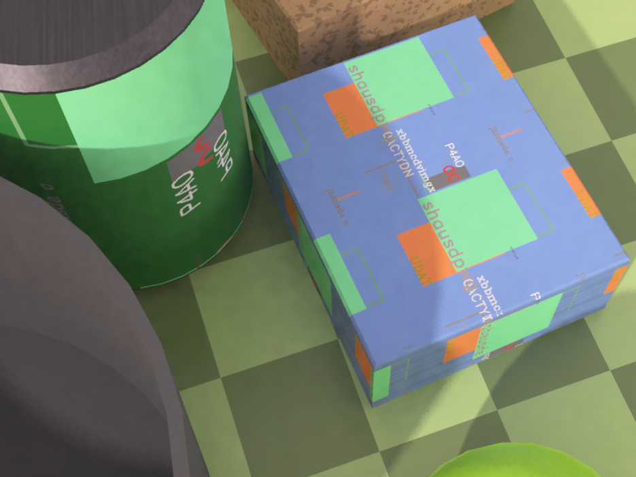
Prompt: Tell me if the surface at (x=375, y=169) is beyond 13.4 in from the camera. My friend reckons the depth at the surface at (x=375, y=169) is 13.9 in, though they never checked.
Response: Nope.

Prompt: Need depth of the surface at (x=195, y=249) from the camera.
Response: 11.9 in.

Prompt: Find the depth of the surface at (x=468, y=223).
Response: 11.2 in.

